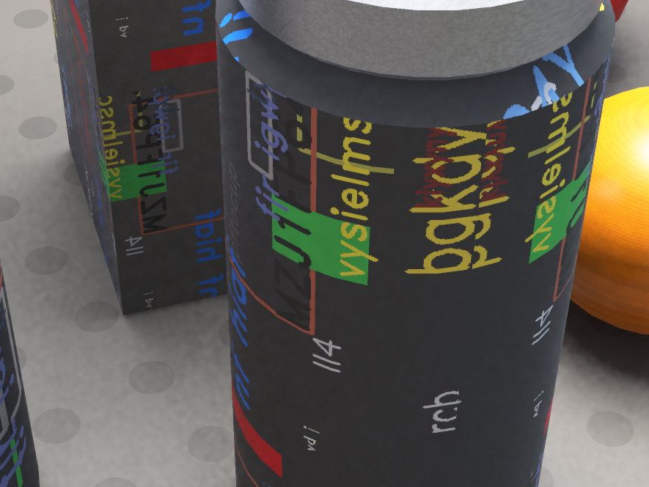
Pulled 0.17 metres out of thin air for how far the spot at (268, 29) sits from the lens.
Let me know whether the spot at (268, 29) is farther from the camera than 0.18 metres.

Yes

